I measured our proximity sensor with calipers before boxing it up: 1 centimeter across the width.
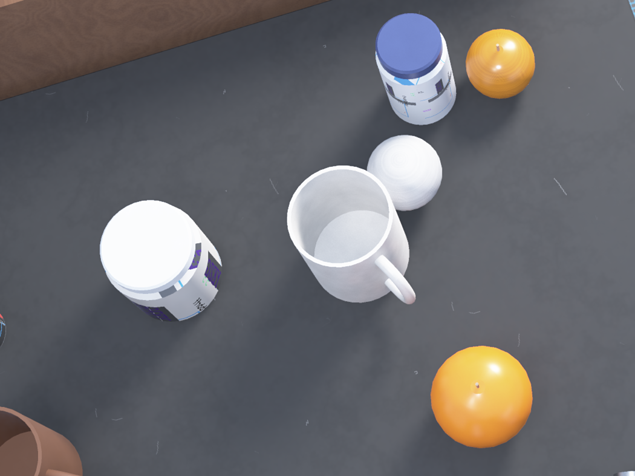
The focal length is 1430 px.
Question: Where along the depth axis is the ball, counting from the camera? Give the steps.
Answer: Real size: about 5.4 cm
Opposite edges: (385, 186), (434, 150)
Size in the image = sqrt((434 - 385)^2 + (186 - 150)^2) = 61 px
Depth = focal length * real size / size in the image = 1430 * 5.4 / 61 = 126.6 cm
